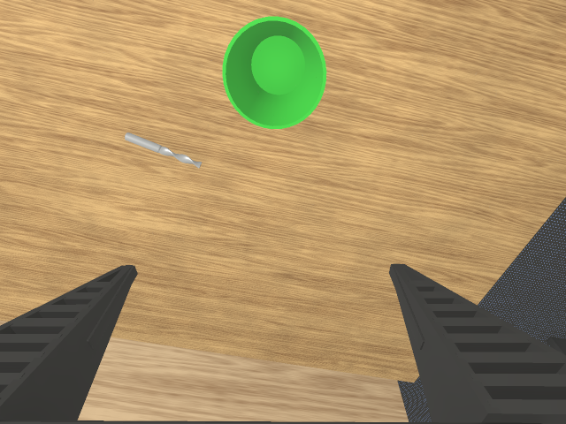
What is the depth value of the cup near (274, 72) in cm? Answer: 33.5 centimetres
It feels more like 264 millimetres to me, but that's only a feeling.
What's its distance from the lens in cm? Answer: 33.5 centimetres
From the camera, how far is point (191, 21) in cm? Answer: 31.5 centimetres
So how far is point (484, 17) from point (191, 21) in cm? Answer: 29.5 centimetres
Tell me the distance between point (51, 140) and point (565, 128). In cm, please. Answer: 62.9 centimetres
